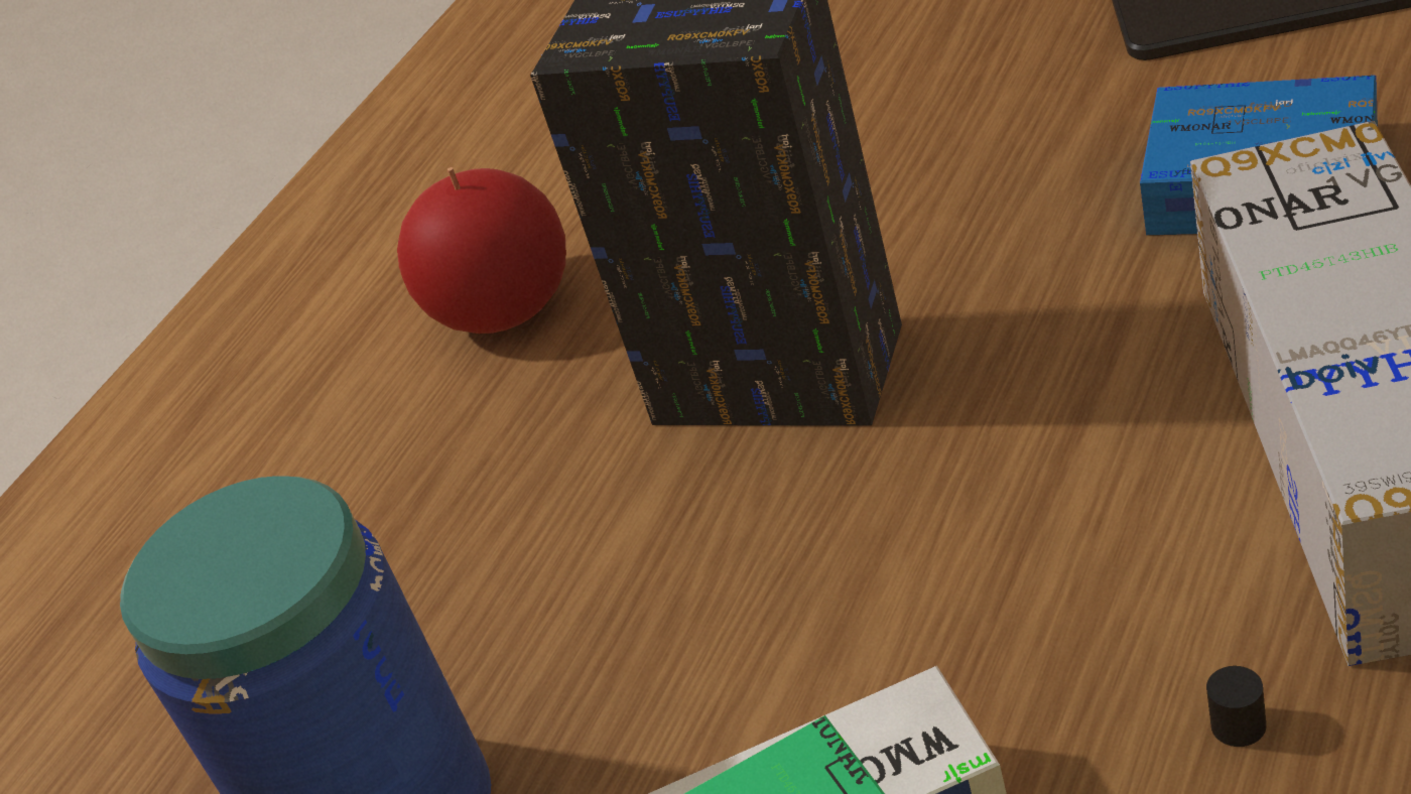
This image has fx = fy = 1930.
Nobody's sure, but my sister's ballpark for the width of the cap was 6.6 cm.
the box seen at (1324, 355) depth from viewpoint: 63.1 cm
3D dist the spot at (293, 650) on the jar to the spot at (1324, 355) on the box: 34.1 cm
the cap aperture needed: 1.7 cm
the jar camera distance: 56.3 cm
